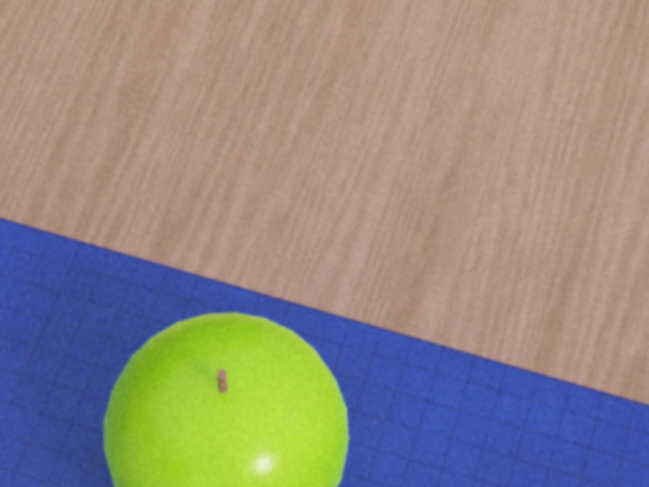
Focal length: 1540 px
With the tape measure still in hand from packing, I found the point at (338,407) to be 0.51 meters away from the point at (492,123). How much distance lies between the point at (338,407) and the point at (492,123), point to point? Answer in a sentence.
It's 0.51 meters.

